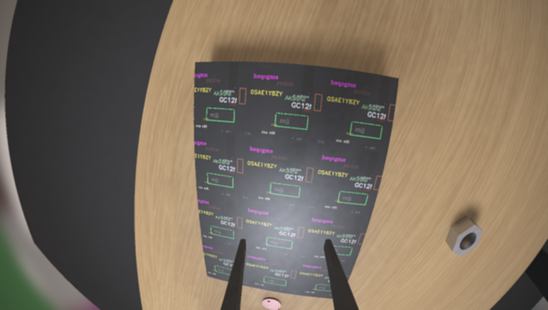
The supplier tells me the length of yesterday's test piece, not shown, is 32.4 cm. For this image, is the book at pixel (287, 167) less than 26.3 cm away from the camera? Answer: yes
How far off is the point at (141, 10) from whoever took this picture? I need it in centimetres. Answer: 103.9
